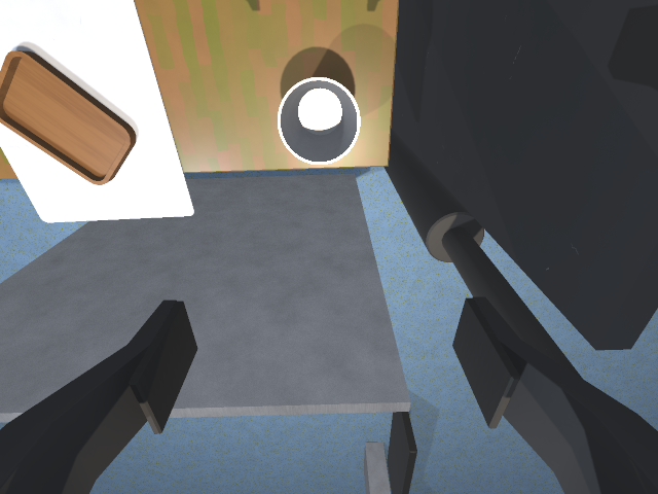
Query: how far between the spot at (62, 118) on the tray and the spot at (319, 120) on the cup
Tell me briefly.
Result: ~336 mm
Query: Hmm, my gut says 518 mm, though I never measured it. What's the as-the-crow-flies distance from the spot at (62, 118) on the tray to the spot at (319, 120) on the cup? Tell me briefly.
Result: Approximately 336 mm.
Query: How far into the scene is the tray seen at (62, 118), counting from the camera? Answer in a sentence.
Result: The tray seen at (62, 118) sits about 419 mm away.
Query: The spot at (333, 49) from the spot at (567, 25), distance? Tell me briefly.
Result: Looks like 257 mm.
